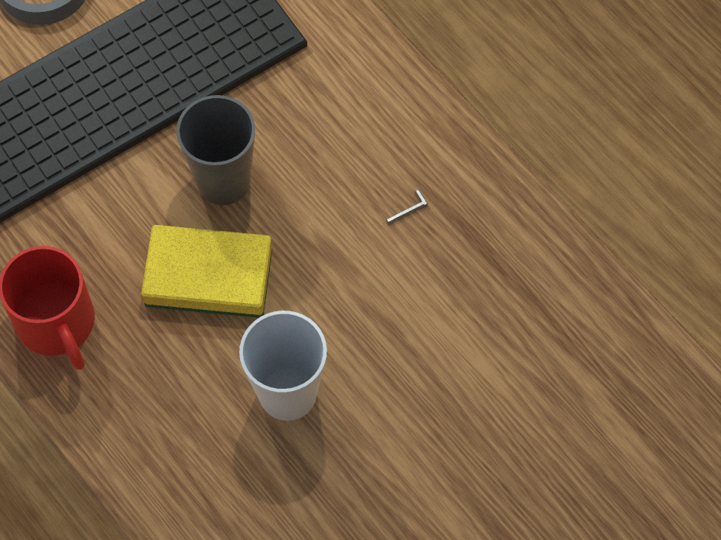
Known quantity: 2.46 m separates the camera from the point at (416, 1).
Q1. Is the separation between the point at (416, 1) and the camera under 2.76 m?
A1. yes

